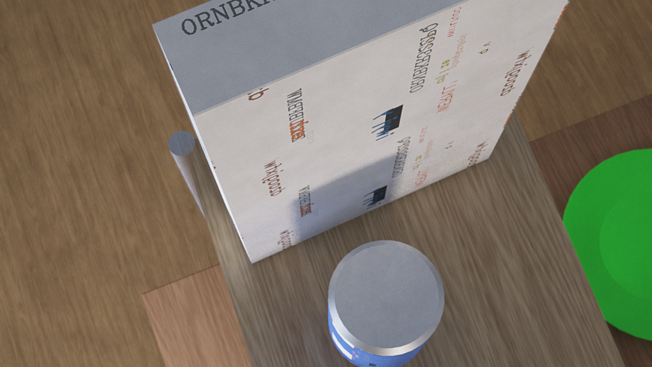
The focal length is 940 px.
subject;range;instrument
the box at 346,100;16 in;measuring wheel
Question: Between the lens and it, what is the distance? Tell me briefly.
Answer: It's 16 in.

